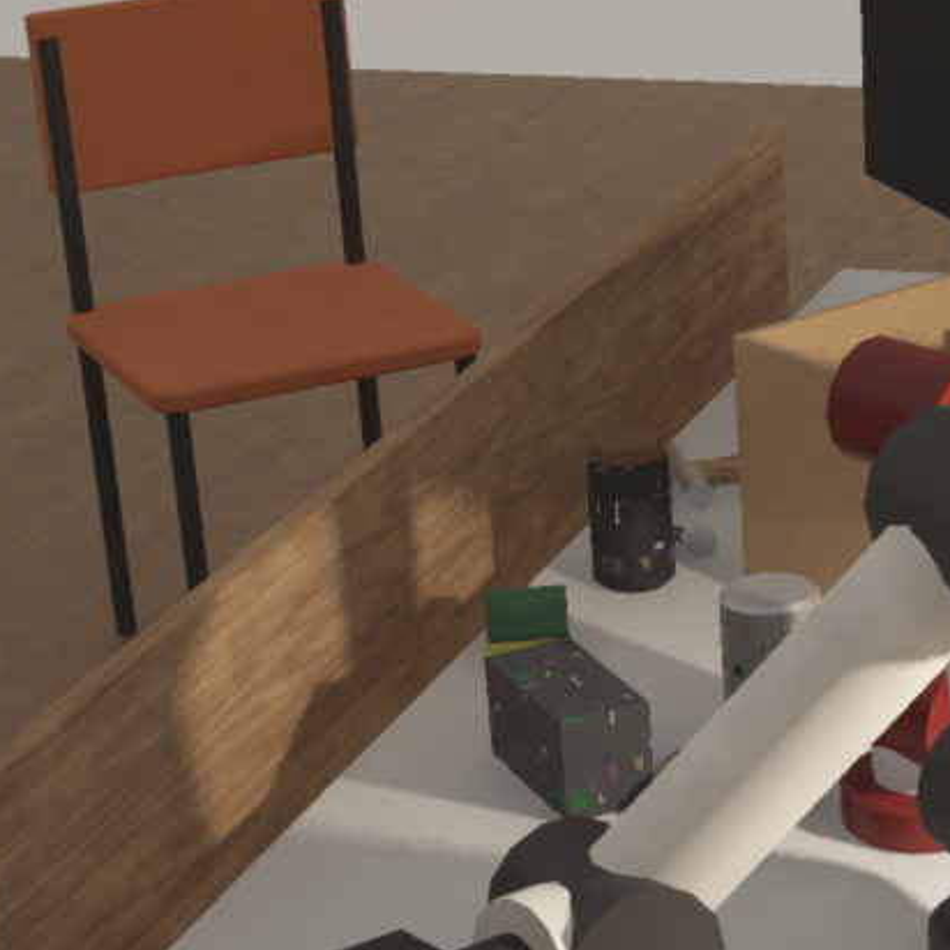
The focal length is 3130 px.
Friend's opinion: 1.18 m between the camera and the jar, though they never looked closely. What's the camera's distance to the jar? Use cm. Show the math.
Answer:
Actual size ≈ 6.5 cm
Edges: (588, 511), (668, 506)
Size in pixels = √((668 − 588)² + (511 − 506)²) = 80 px
Distance = focal length × actual size / size in pixels = 3130 × 6.5 / 80 = 254.3 cm
